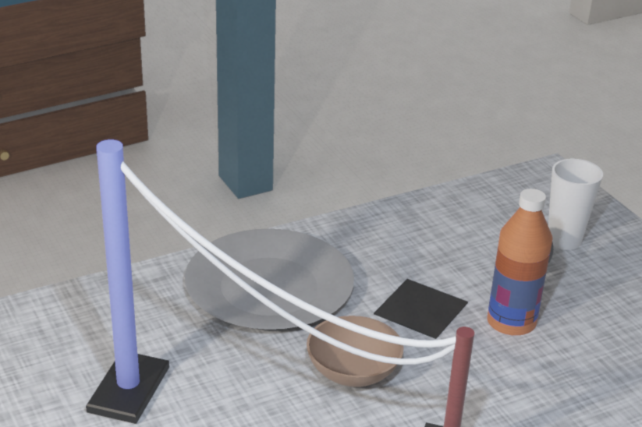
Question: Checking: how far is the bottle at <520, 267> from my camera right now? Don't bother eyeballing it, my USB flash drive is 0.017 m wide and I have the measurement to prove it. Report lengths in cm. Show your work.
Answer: True size ≈ 6.2 cm
Edge pixels: (496, 257), (547, 266)
Size in the image = √((547 − 496)² + (266 − 257)²) = 52 px
Focal length ≈ 1230 px
Distance = focal length × true size ÷ size in the image = 1230 × 6.2 ÷ 52 = 146.7 cm
